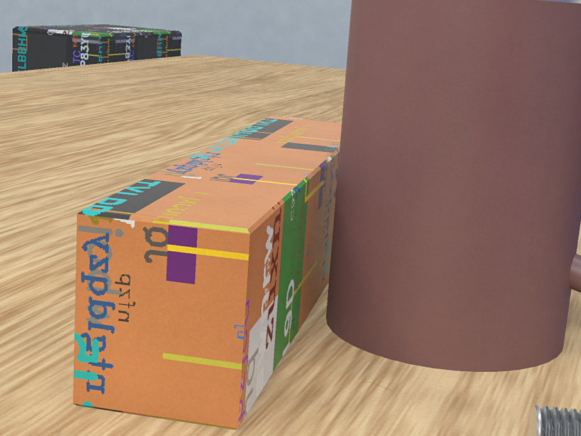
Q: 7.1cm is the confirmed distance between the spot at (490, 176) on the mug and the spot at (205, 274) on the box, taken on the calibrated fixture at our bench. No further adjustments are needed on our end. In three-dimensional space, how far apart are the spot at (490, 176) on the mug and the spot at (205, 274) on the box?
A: 7.1cm
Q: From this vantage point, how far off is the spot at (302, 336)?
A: 24.7cm
